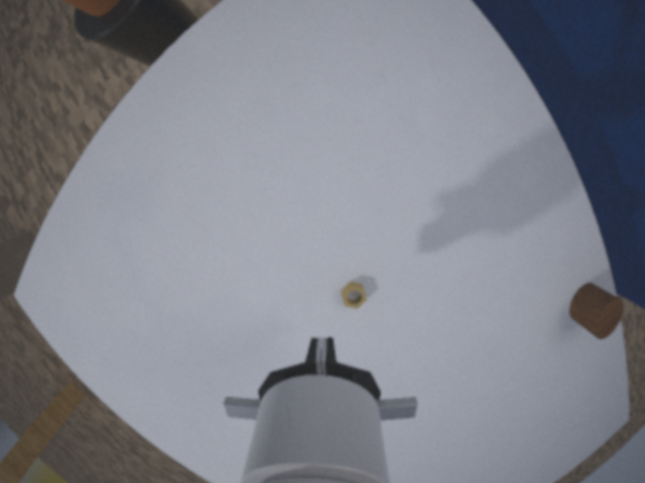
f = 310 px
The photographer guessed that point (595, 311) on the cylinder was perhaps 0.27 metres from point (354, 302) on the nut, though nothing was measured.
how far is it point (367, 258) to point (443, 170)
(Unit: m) 0.096 metres
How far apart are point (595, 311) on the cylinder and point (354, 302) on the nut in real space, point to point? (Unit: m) 0.256 metres
